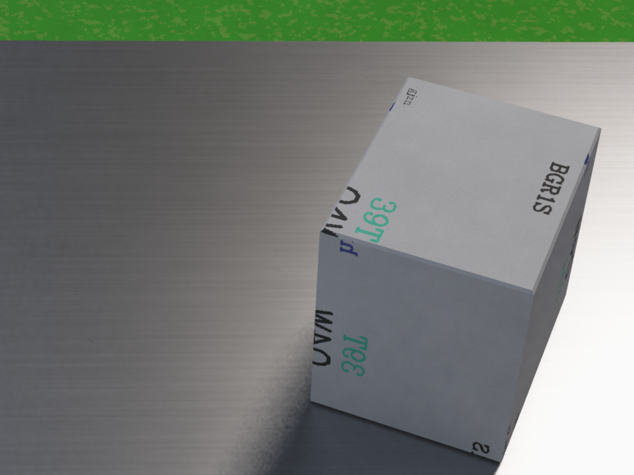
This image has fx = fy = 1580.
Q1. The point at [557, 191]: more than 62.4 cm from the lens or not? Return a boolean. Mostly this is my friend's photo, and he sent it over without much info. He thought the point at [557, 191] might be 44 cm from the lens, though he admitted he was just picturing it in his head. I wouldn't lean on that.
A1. false

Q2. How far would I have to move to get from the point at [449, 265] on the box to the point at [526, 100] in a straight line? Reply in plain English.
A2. Taking depth into account, the point at [449, 265] on the box and the point at [526, 100] are 18 cm apart.

